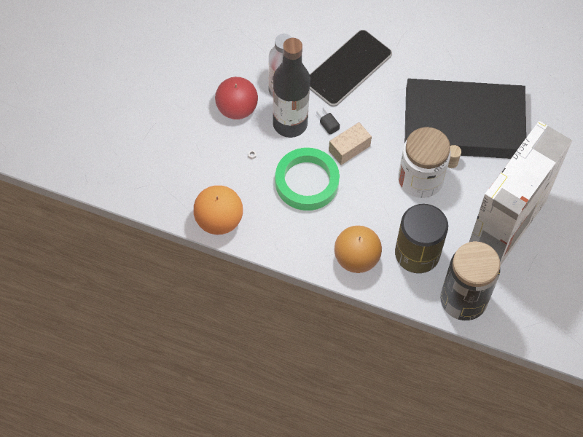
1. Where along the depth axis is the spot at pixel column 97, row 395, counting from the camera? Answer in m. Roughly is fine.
2.8 metres
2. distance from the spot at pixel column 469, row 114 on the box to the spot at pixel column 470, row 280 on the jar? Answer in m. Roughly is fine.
0.4 metres
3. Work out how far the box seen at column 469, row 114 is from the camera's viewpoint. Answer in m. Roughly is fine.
2.2 metres
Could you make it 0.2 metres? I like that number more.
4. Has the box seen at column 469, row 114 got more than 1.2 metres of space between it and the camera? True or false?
true
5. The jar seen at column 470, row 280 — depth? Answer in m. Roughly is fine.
1.9 metres
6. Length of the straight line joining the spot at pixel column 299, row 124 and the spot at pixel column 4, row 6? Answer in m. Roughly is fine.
0.6 metres
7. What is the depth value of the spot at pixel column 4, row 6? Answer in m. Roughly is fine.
2.3 metres
